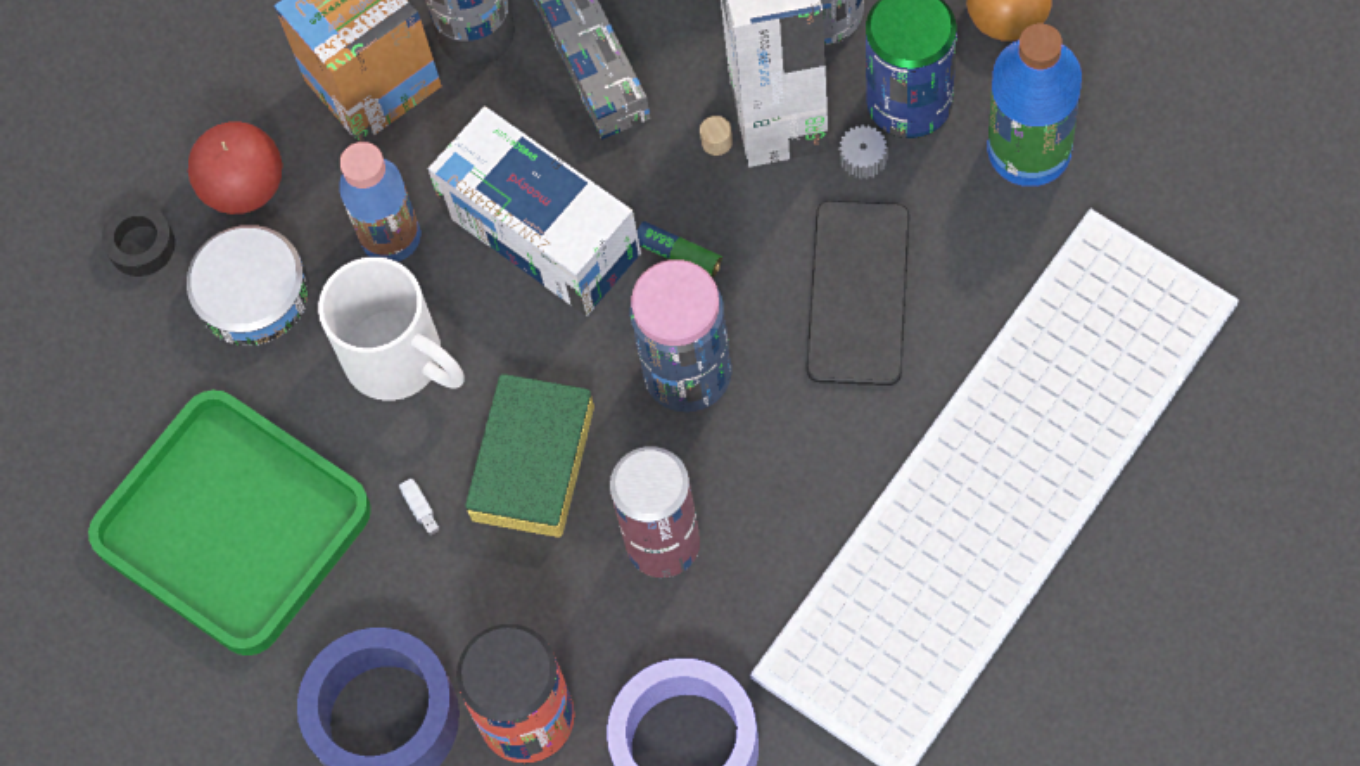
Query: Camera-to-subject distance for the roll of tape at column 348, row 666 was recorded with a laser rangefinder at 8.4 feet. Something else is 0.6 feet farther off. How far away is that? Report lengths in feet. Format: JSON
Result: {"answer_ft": 9}
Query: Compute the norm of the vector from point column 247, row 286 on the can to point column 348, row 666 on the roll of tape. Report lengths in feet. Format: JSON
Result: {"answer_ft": 1.3}
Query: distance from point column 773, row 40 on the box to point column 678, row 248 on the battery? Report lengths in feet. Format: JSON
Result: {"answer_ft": 0.9}
